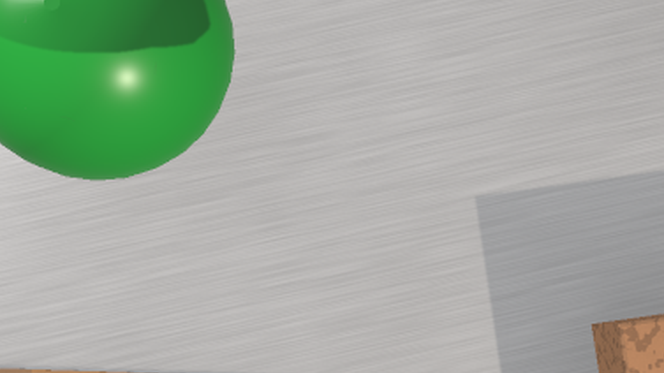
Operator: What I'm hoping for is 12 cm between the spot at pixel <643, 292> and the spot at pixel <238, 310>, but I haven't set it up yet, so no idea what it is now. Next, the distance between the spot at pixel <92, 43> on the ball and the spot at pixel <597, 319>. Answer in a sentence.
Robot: From the spot at pixel <92, 43> on the ball to the spot at pixel <597, 319> it is 15 cm.
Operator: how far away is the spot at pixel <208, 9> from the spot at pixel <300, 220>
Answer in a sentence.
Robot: The direct distance between the spot at pixel <300, 220> and the spot at pixel <208, 9> works out to 6.8 cm.
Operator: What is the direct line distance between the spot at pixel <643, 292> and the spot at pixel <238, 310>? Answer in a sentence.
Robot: Going straight from the spot at pixel <643, 292> to the spot at pixel <238, 310> covers 11.2 cm.
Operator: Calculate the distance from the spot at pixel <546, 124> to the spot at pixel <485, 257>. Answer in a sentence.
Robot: The vector from the spot at pixel <546, 124> to the spot at pixel <485, 257> has a length of 4.2 cm.
